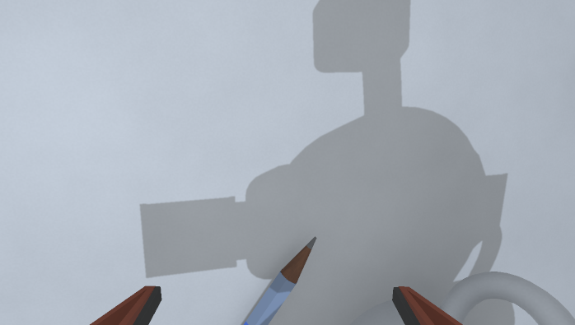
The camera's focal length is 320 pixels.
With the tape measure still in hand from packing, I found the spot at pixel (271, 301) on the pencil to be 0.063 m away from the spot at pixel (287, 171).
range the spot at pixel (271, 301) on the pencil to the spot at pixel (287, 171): 0.063 m.
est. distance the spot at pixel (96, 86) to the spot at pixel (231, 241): 0.09 m.
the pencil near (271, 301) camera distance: 0.154 m.
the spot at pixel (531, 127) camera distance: 0.18 m.
